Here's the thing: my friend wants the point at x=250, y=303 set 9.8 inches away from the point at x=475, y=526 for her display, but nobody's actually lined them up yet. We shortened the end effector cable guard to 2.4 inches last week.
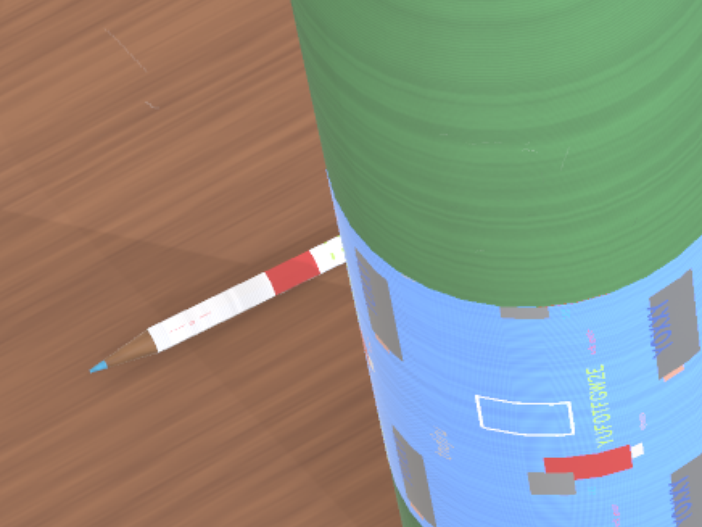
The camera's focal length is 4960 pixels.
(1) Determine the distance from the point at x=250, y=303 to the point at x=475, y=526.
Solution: In the real scene, the point at x=250, y=303 and the point at x=475, y=526 are separated by 5 inches, point to point.
